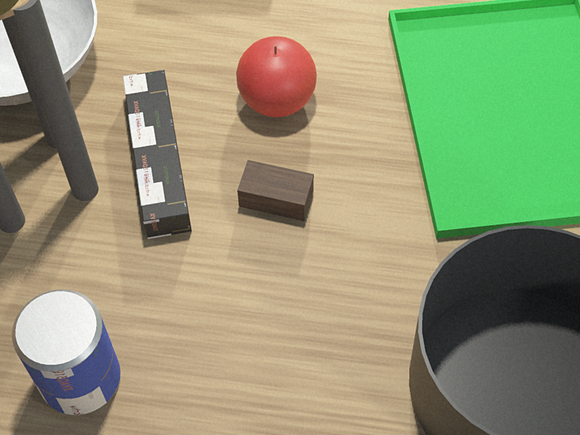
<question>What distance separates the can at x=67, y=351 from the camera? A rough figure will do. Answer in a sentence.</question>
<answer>The distance between the lens and the can at x=67, y=351 is 83 cm.</answer>
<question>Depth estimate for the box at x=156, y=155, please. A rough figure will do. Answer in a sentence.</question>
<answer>The depth at the box at x=156, y=155 is 102 cm.</answer>
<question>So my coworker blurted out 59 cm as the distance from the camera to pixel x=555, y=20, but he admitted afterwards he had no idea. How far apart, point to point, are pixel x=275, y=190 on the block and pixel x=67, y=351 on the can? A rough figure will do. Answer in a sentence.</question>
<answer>A straight line from pixel x=275, y=190 on the block to pixel x=67, y=351 on the can would be 27 cm long.</answer>
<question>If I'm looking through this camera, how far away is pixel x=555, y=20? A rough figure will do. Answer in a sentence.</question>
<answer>The range from the camera to pixel x=555, y=20 is 114 cm.</answer>
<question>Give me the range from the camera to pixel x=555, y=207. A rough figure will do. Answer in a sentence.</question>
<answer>In camera coordinates, pixel x=555, y=207 has a depth of 102 cm.</answer>
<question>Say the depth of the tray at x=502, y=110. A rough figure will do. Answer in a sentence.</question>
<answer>Along the camera's viewing axis, the tray at x=502, y=110 is 108 cm out.</answer>
